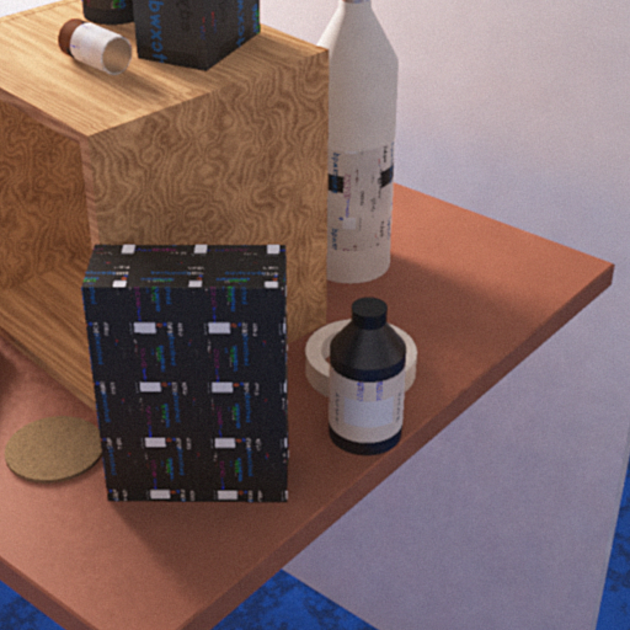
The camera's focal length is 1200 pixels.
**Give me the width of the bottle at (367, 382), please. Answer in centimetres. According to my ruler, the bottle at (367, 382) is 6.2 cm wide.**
6.2

